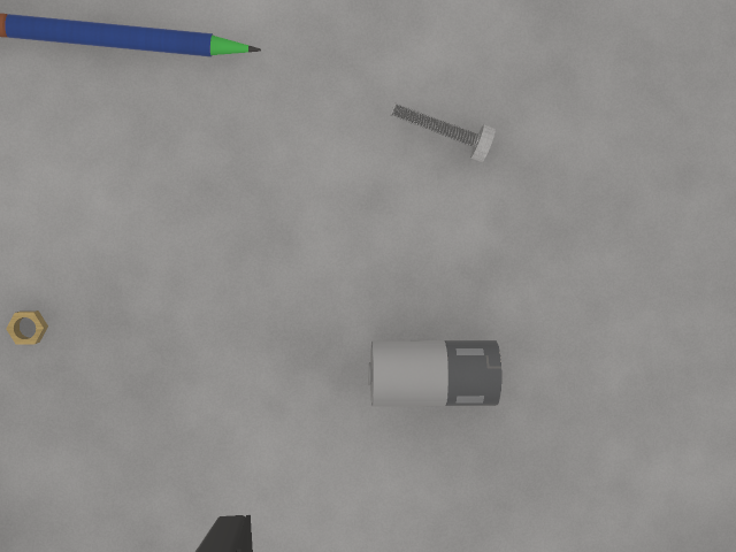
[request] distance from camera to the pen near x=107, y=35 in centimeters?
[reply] The depth of the pen near x=107, y=35 is 36.3 cm.
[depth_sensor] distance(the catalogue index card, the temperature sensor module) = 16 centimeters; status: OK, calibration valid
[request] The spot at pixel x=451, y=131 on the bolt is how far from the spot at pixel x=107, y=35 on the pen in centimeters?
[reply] From the spot at pixel x=107, y=35 on the pen to the spot at pixel x=451, y=131 on the bolt it is 14 cm.
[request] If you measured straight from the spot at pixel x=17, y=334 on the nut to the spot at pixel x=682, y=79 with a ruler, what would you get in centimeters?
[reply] Between the spot at pixel x=17, y=334 on the nut and the spot at pixel x=682, y=79, the distance is 28.8 cm.
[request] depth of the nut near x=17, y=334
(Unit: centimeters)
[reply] The nut near x=17, y=334 sits 37.2 cm from the camera.
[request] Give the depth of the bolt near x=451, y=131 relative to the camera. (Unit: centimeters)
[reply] Seen from the camera, the bolt near x=451, y=131 lies at a depth of 36.9 cm.
